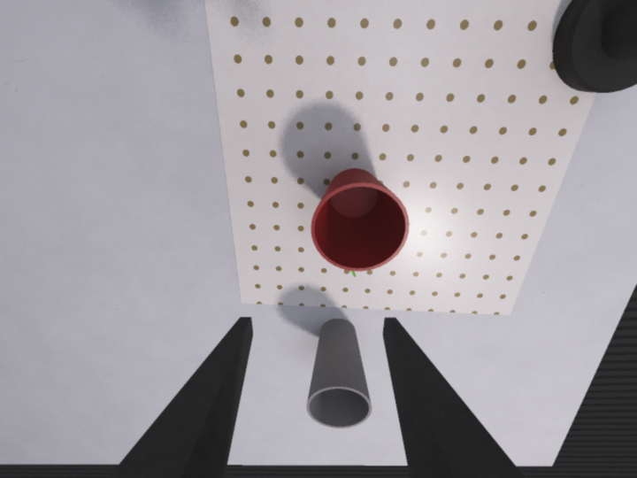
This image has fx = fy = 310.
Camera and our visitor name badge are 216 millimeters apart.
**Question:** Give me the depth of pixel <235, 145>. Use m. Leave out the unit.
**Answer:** 0.314

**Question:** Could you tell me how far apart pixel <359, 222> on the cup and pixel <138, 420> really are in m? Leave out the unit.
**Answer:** 0.535

